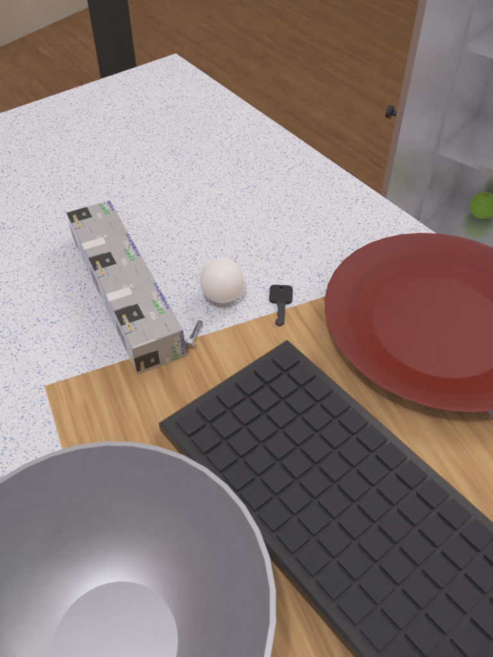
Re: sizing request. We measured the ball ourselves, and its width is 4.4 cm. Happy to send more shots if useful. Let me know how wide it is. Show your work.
True size = 4.4 cm (your figure)
There's nothing to calculate: the width is 4.4 cm.
